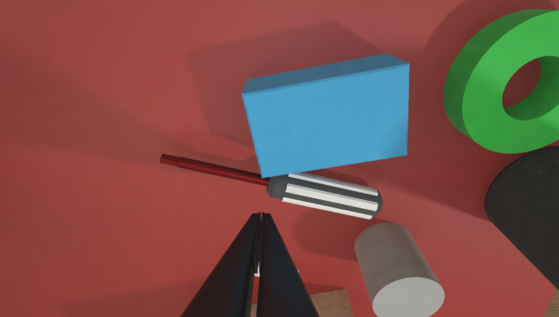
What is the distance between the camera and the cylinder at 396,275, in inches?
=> ~6.7 in
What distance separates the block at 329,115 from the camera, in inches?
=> ~5.4 in
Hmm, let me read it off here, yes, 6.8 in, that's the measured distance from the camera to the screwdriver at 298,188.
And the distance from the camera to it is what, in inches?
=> 6.8 in
